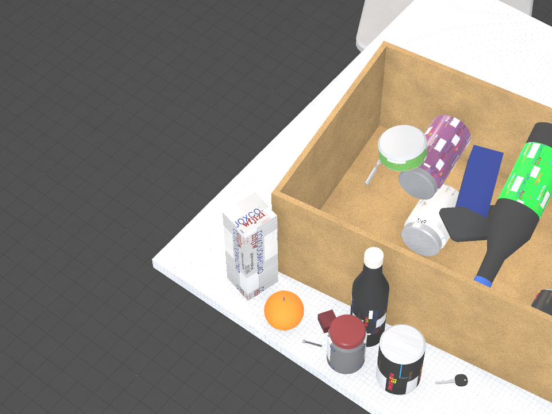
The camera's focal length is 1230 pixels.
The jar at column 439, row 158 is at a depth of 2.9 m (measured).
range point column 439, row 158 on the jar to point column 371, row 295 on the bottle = 0.4 m.
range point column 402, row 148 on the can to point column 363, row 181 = 0.3 m.
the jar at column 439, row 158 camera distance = 2.9 m.
